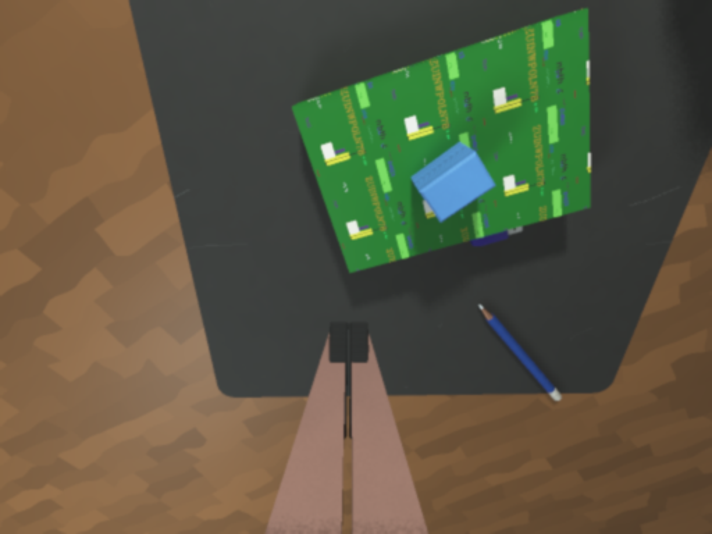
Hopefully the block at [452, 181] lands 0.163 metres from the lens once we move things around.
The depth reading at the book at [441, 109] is 0.227 metres.
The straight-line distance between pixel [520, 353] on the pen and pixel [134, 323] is 0.356 metres.
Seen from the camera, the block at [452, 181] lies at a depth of 0.211 metres.
